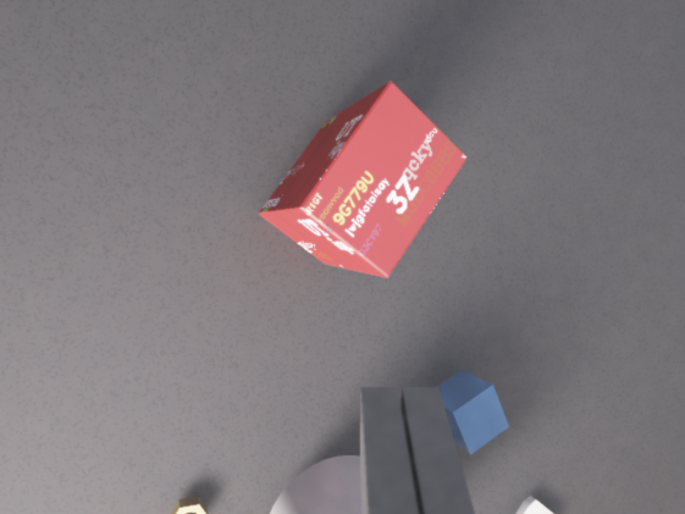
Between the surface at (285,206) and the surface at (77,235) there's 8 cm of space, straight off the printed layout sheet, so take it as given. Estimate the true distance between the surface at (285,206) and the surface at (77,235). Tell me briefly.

It comes to 8 cm.

